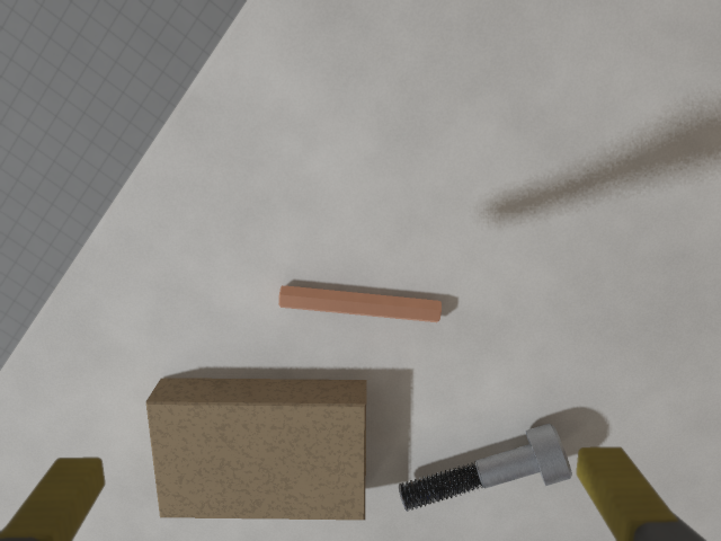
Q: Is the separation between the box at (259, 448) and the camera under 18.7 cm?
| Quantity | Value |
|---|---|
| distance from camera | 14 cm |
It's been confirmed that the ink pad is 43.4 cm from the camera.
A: Yes.
